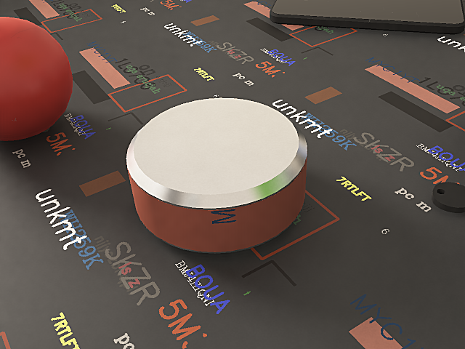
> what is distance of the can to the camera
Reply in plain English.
23 cm or so.
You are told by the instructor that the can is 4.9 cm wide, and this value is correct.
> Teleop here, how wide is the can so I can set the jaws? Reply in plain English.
4.9 cm, as you mentioned.
